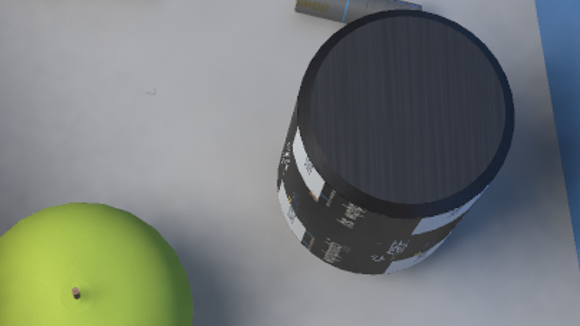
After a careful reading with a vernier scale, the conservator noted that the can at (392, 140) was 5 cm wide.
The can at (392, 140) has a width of 5 cm.
